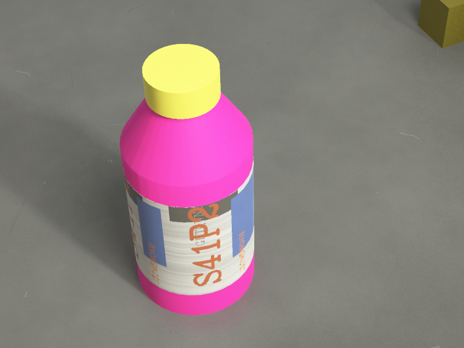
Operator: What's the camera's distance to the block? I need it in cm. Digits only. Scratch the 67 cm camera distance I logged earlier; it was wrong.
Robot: 54.7
